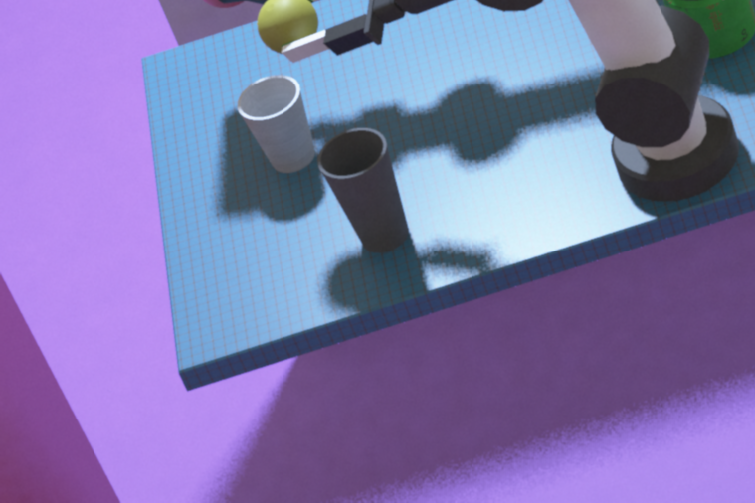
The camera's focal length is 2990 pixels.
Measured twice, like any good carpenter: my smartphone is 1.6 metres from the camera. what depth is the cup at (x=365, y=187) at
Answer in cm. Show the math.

True span ≈ 6.0 cm
Edge pixels: (340, 204), (395, 177)
Span in the image = √((395 - 340)² + (204 - 177)²) = 61 px
Depth = focal length · true span / span in the image = 2990 · 6.0 / 61 = 294.1 cm
